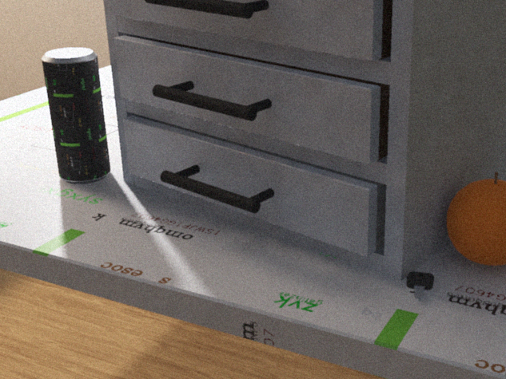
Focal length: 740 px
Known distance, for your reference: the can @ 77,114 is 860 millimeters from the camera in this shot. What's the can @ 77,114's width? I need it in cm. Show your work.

Depth ≈ 86.0 cm (given)
Endpoints: (51, 119), (103, 111)
Apparent size = √((103 - 51)² + (119 - 111)²) = 53 px
True size = depth × apparent size / focal length = 86.0 × 53 / 740 = 6.2 cm
